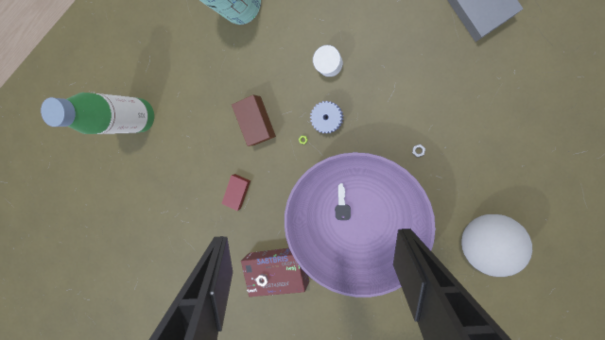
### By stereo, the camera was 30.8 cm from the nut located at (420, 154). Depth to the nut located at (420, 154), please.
30.8 cm.

